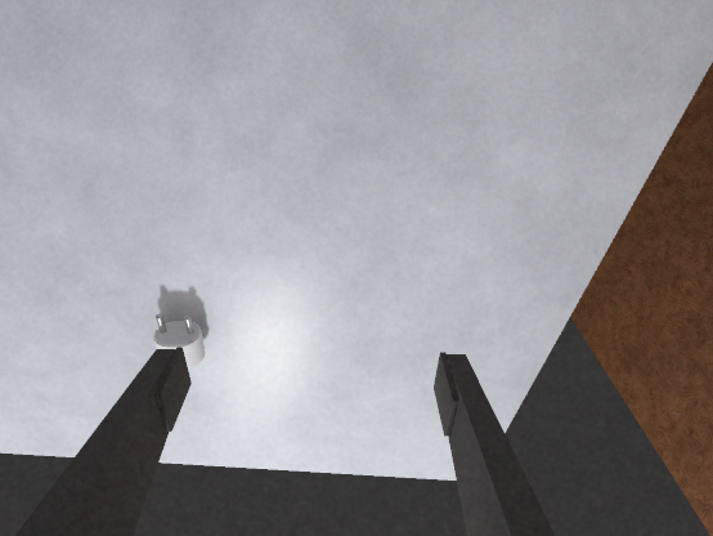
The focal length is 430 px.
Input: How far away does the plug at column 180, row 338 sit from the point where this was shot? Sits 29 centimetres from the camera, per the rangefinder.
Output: 29 centimetres.
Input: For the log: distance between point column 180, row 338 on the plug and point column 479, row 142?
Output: 22.7 centimetres.
